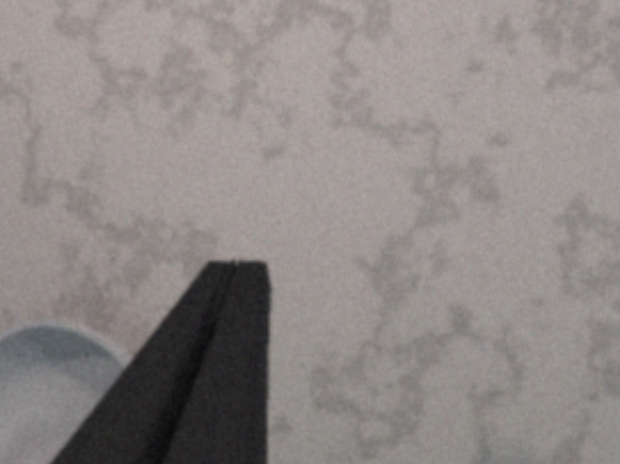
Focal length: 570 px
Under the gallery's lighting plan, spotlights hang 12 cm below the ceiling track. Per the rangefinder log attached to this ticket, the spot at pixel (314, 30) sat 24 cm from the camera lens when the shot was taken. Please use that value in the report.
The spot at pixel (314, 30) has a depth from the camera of 24 cm.
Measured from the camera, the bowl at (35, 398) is 31 cm away.
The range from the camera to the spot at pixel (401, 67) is 23 cm.
